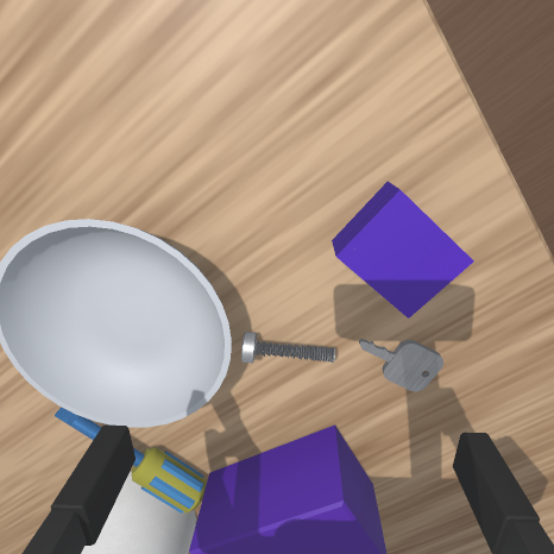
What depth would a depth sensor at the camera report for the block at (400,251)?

147 millimetres

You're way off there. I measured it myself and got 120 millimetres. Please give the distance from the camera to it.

120 millimetres

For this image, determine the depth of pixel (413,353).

152 millimetres

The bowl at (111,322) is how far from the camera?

155 millimetres

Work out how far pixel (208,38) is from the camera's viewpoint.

118 millimetres

